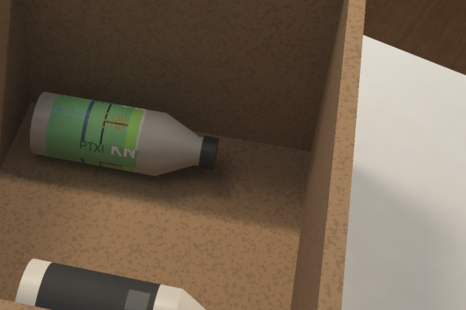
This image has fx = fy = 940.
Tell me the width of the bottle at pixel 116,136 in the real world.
I'd estimate 5.7 cm.
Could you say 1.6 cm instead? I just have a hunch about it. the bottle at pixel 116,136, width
5.7 cm, roughly.
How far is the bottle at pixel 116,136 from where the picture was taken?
The depth is 82.8 cm.
